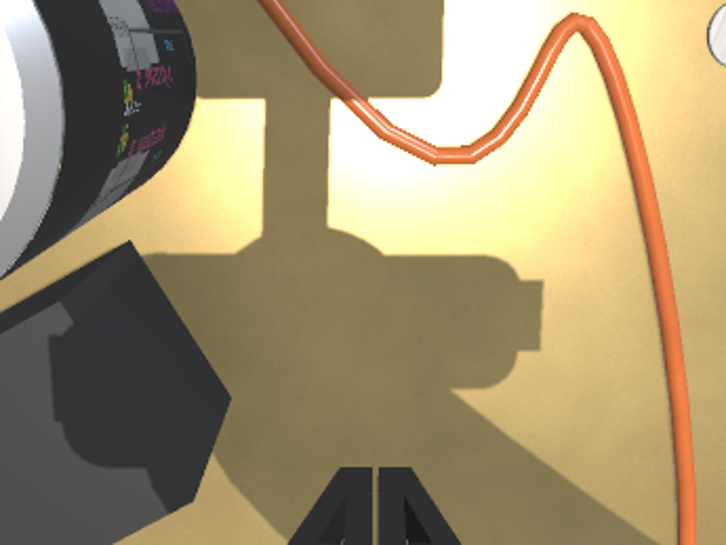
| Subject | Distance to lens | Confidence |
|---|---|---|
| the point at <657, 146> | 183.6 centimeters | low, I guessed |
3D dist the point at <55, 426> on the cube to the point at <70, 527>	2.6 centimeters
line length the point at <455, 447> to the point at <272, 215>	9 centimeters
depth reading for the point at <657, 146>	23 centimeters
